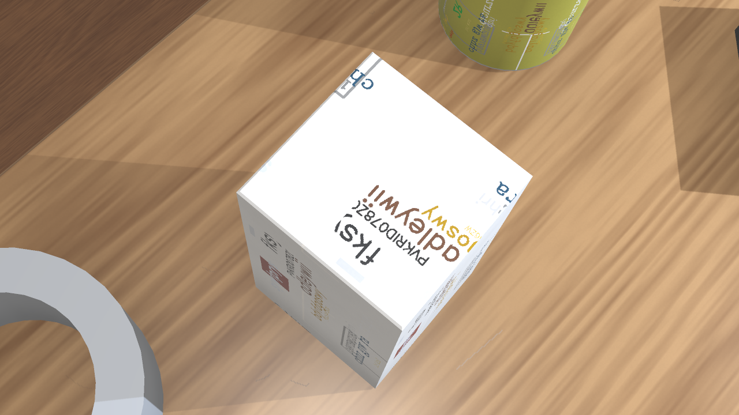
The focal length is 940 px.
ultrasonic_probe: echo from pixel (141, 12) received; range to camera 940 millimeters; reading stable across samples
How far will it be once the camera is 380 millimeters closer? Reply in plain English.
Going by the figure you gave, it's 560 millimeters.

